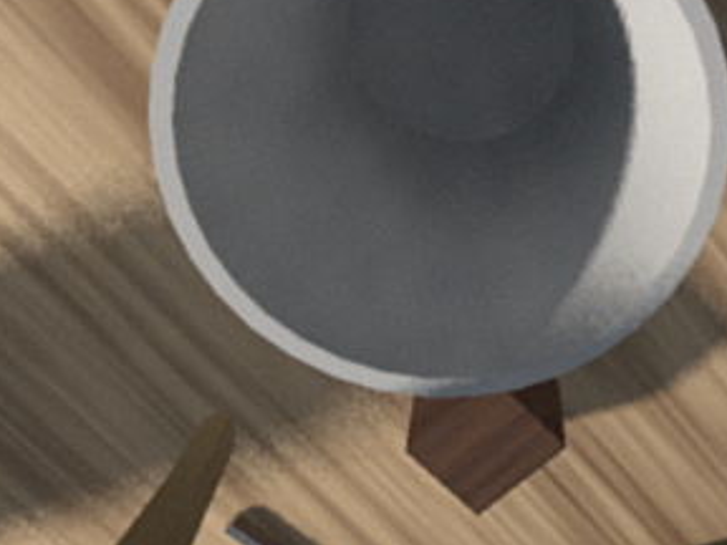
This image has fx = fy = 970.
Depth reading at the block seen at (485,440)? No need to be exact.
Roughly 8 in.
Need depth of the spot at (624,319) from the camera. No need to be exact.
Roughly 5 in.
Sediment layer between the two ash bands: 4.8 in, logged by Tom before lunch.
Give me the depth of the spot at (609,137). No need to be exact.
Roughly 6 in.
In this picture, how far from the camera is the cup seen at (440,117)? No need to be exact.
Roughly 8 in.
